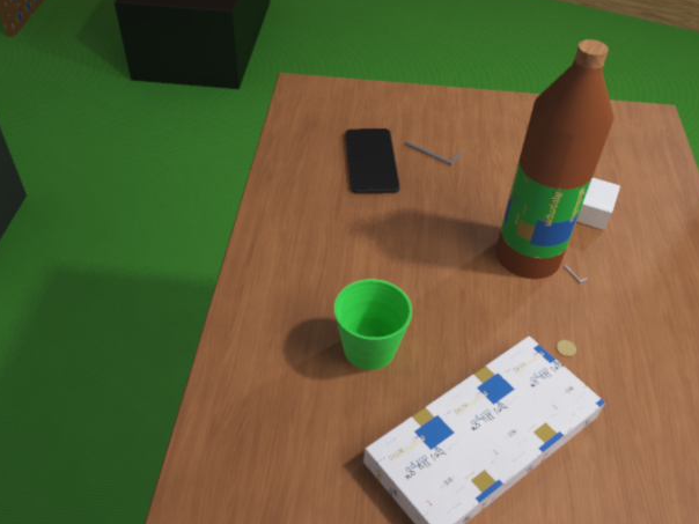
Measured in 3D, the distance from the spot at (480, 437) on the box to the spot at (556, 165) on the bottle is 31.2 cm.
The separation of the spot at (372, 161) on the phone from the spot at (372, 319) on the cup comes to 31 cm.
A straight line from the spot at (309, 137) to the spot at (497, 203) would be 30.9 cm long.
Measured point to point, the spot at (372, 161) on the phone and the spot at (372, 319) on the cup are 31 cm apart.
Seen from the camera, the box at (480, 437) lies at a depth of 74.1 cm.
